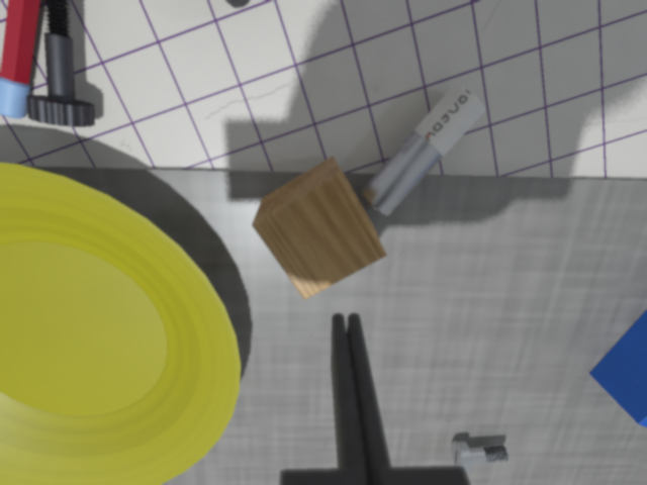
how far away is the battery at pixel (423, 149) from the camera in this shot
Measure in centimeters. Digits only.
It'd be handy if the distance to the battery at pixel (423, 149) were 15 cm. 13
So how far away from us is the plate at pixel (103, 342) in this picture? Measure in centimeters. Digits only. 17
